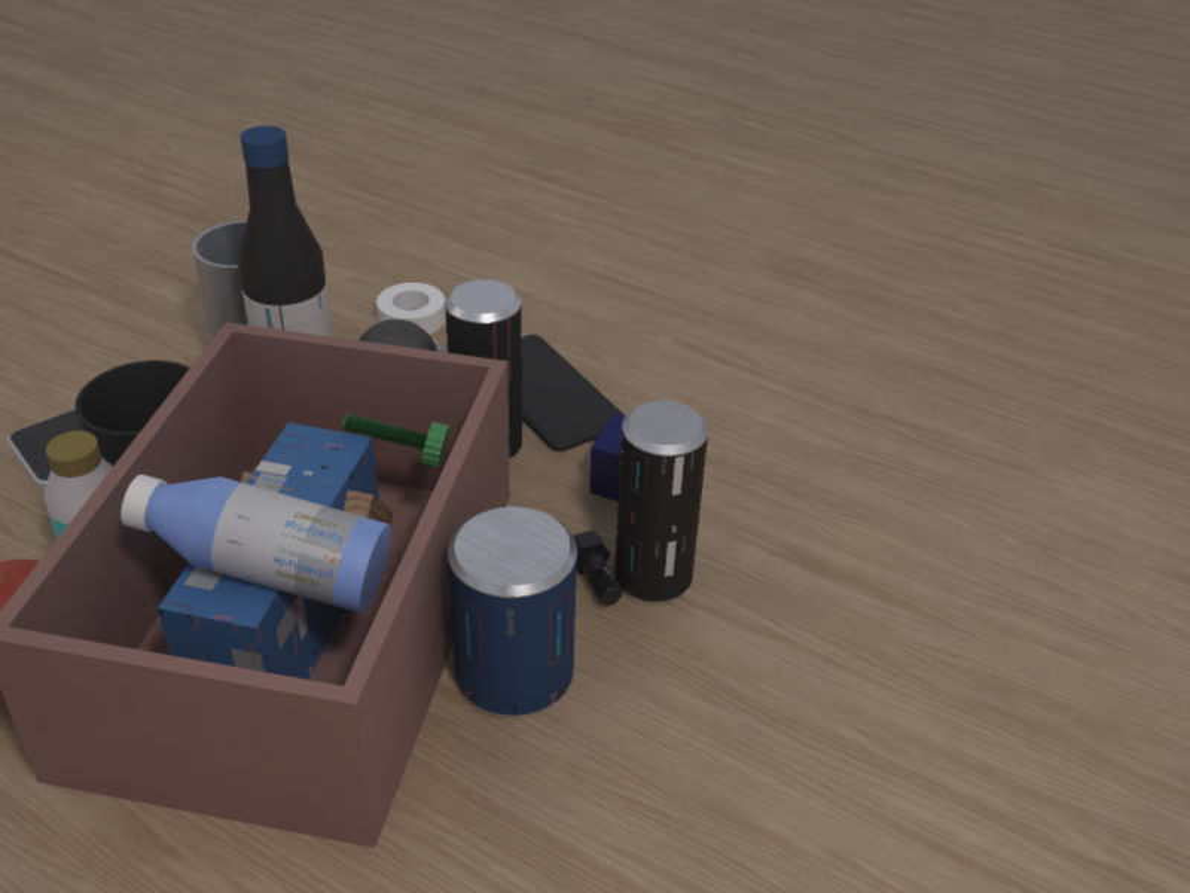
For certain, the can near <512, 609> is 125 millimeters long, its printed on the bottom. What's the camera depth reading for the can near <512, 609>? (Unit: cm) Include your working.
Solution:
Real size = 12.5 cm (as stated)
Endpoints: (512, 508), (512, 715)
Size in the image = 715 − 508 = 207 px
Focal length ≈ 1280 px
Distance = focal length × real size ÷ size in the image = 1280 × 12.5 ÷ 207 = 77.3 cm
